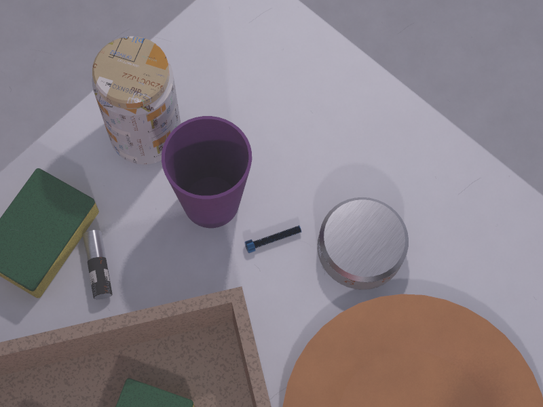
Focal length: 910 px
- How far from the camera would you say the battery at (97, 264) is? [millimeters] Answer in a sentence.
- The z-distance from the camera to the battery at (97, 264) is 869 mm.
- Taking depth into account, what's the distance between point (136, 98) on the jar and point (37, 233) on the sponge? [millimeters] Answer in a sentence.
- In the real scene, point (136, 98) on the jar and point (37, 233) on the sponge are separated by 171 mm, point to point.
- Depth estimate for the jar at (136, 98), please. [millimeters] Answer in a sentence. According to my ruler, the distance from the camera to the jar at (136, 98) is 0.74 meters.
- The camera sees the jar at (136, 98) at a depth of 740 mm.
